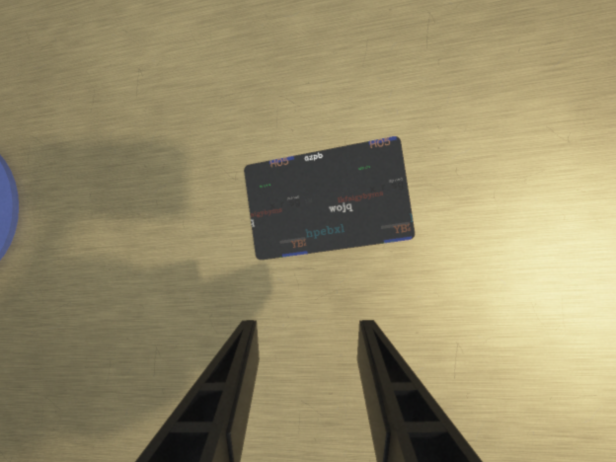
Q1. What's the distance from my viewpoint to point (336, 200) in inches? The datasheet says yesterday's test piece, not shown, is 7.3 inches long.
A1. 7 inches

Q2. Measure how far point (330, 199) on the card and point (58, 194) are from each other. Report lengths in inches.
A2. 6.8 inches

